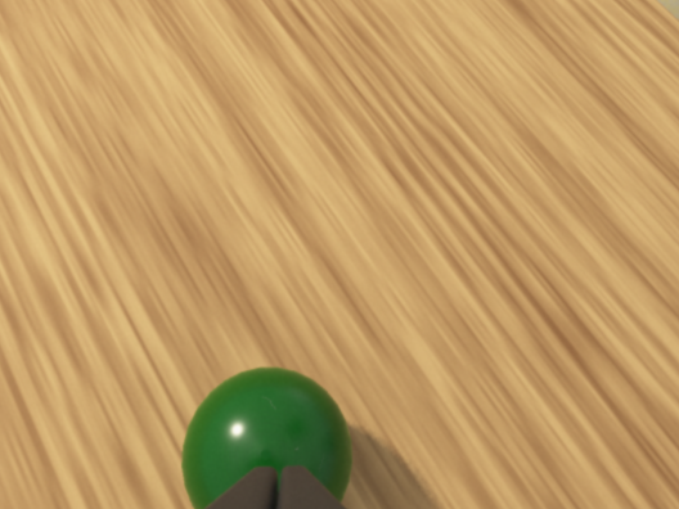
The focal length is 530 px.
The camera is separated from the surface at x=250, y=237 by 23 cm.
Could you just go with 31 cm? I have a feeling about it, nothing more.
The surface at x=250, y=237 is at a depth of 23 cm.
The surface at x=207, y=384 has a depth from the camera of 21 cm.
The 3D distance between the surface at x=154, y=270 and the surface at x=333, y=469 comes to 12 cm.
